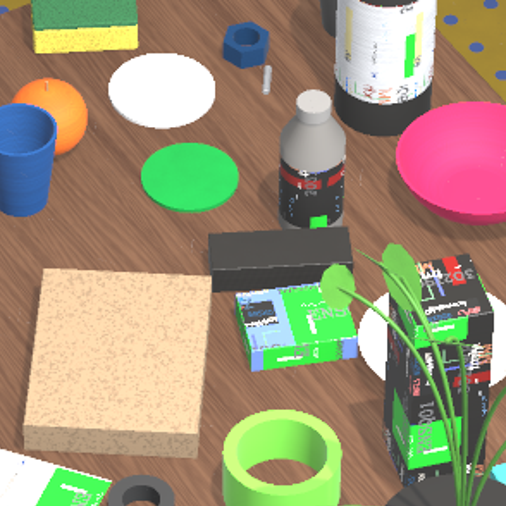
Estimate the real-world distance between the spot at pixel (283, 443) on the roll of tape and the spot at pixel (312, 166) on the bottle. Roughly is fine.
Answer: 27 cm
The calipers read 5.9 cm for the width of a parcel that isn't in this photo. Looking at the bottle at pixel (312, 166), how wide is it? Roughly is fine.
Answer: 6 cm
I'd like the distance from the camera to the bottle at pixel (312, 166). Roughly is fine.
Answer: 413 cm
